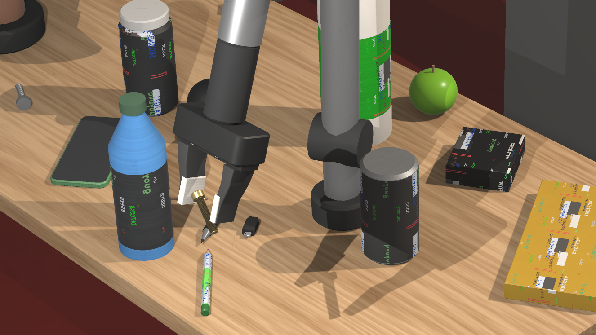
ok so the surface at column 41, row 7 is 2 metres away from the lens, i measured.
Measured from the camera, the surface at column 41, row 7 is 2 metres away.
